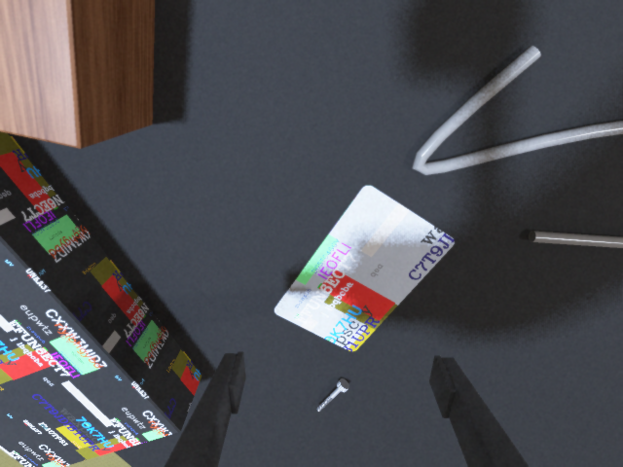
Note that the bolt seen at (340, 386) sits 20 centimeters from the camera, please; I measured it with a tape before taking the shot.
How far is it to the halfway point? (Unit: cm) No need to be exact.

That comes to 10 centimeters.

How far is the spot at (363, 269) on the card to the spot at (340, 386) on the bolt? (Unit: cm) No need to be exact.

I get 8 centimeters.

